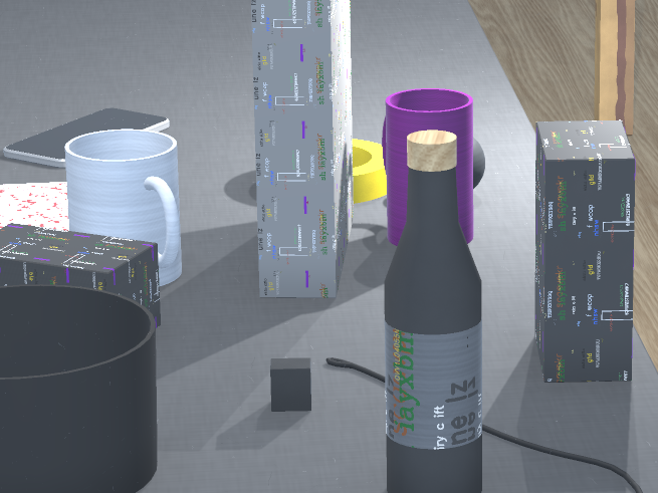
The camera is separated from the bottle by 173 centimeters.
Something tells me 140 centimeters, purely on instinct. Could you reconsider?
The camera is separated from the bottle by 173 centimeters.
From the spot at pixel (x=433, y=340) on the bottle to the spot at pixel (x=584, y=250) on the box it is 23 centimeters.
